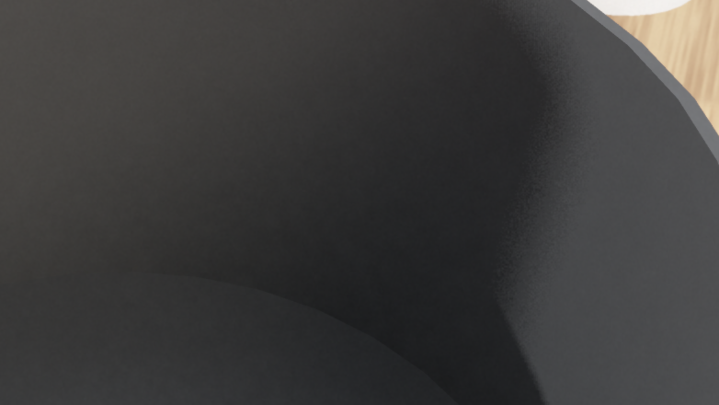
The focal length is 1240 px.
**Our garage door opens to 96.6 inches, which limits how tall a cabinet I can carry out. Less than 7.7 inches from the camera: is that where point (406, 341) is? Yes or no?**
No

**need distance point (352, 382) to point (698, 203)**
4.9 inches

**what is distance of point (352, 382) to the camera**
11.8 inches

